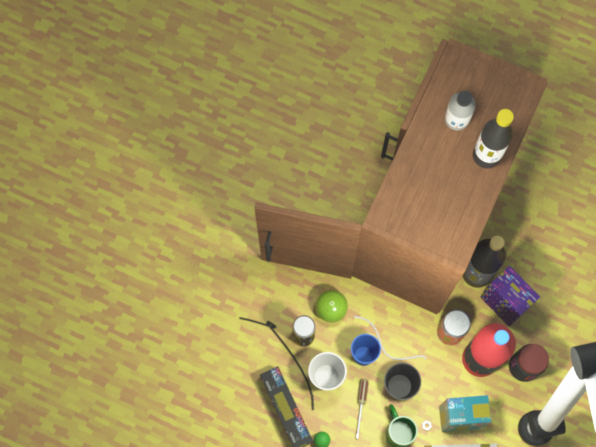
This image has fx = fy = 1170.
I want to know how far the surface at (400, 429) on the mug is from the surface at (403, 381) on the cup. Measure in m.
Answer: 0.1 metres
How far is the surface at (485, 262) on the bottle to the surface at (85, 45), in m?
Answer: 1.2 metres
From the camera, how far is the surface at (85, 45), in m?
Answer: 3 metres
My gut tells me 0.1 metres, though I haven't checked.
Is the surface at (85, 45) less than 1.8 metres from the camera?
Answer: no
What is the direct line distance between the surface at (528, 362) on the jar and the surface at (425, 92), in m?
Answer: 0.7 metres
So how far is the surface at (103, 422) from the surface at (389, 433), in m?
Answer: 0.7 metres
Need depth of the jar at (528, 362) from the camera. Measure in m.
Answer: 2.7 metres
